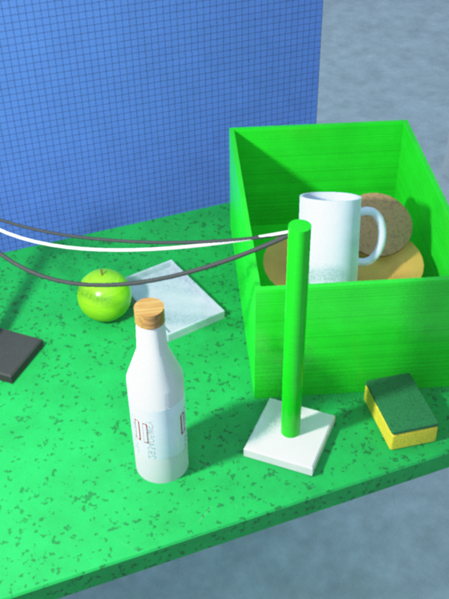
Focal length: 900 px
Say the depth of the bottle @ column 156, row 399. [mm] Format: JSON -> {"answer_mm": 931}
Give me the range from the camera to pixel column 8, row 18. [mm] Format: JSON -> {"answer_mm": 1367}
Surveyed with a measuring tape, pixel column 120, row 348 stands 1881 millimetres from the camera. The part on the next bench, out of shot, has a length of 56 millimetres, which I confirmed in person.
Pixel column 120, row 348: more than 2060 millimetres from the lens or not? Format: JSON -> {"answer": false}
